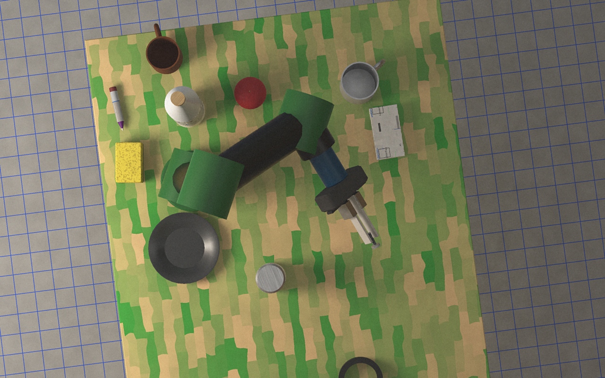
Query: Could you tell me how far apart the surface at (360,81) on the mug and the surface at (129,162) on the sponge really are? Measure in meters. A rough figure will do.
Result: 0.6 m
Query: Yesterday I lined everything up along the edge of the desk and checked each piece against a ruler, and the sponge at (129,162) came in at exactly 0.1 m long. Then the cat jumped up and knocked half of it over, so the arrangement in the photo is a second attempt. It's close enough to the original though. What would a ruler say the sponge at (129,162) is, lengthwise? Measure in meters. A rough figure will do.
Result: 0.1 m
